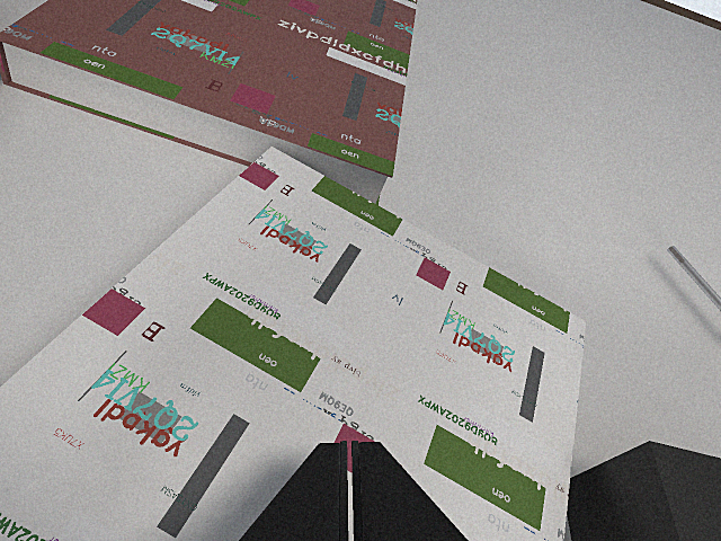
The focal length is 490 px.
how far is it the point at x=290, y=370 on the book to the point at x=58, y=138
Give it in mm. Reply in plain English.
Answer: Around 133 mm, point to point.
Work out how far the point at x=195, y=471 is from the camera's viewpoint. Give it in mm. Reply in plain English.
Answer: Maybe 117 mm.
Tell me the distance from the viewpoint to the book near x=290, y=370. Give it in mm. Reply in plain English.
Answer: The book near x=290, y=370 sits about 141 mm away.
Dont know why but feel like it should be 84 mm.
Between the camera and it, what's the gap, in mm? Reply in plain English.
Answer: Around 141 mm.
